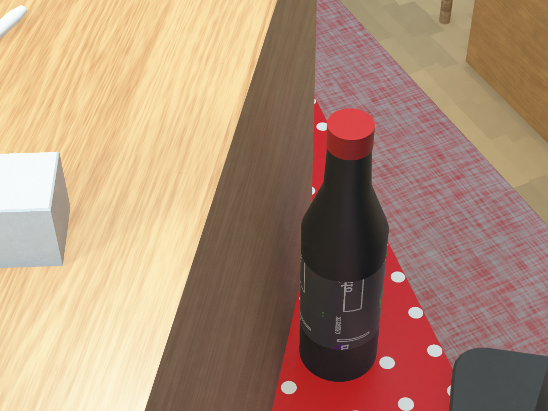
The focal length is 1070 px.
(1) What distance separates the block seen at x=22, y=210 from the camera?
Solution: Roughly 0.415 metres.
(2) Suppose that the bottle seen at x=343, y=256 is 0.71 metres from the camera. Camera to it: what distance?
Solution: That's 0.71 metres.
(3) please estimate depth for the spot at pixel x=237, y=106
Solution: The depth is 0.51 metres.
